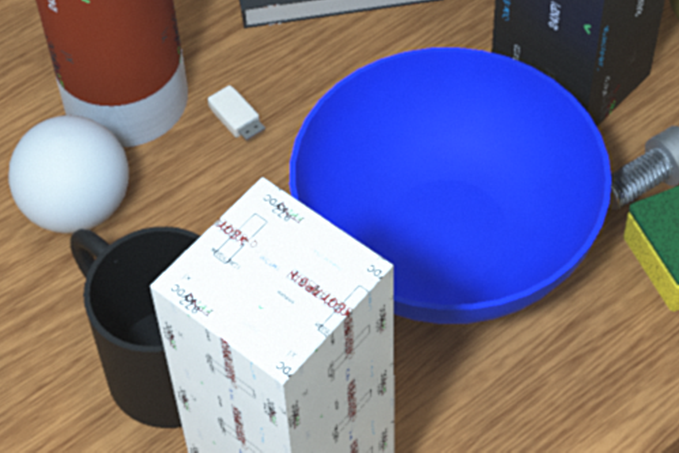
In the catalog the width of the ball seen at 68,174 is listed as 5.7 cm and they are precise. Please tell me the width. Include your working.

Real size ≈ 5.7 cm (your figure)
Answer: 5.7 cm
